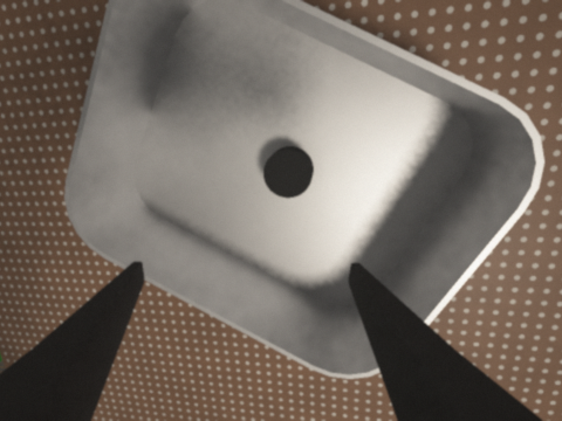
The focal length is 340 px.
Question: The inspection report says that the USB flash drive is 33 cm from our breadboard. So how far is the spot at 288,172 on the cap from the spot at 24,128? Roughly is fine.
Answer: About 26 cm, straight-line.

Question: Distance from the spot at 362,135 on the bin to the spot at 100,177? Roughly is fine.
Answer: The distance is about 20 cm.

